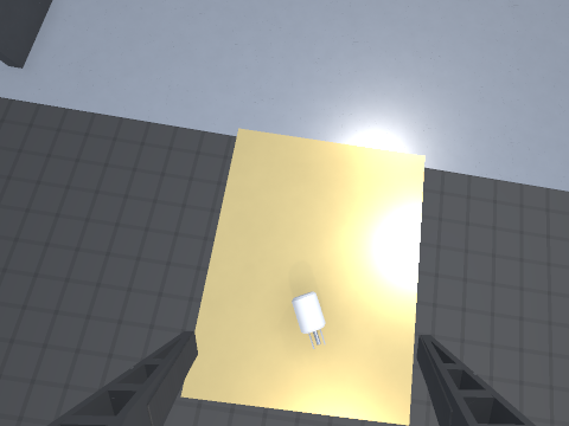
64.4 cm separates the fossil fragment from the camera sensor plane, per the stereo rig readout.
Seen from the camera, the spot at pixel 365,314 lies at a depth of 34.9 cm.
